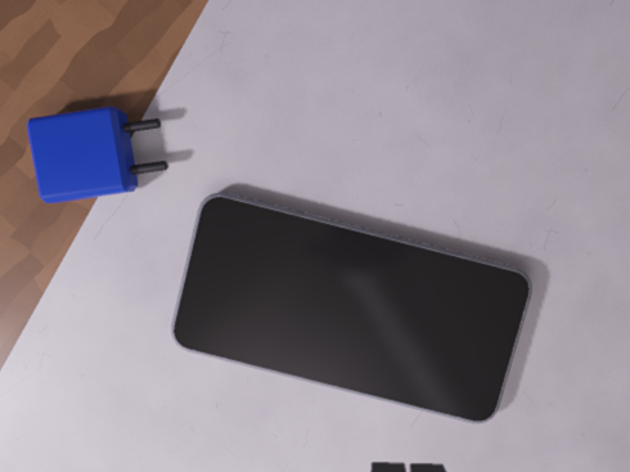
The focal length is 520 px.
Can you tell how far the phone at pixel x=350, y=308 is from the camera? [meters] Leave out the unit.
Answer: 0.239
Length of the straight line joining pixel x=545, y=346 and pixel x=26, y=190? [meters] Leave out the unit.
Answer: 0.256
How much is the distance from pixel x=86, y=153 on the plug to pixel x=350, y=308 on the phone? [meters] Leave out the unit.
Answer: 0.135
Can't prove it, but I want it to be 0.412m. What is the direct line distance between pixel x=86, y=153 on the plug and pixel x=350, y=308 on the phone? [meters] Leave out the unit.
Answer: 0.135
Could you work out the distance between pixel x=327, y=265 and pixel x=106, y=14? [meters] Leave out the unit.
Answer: 0.153
